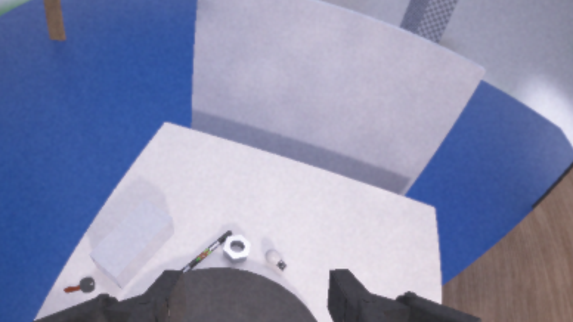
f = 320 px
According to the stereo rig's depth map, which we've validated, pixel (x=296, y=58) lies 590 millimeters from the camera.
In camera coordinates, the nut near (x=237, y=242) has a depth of 411 millimeters.
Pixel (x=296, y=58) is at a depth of 590 millimeters.
